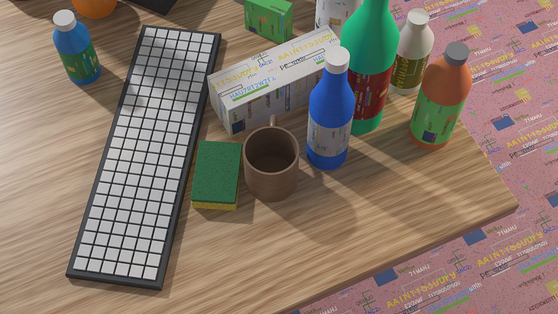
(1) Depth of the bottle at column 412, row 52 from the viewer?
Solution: around 102.4 centimeters
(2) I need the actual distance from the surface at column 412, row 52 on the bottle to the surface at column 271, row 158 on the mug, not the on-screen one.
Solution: around 25.2 centimeters
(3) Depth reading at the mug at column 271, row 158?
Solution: around 105.2 centimeters
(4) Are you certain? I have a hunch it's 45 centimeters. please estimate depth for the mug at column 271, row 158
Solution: around 105.2 centimeters
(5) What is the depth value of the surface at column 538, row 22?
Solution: around 218.8 centimeters
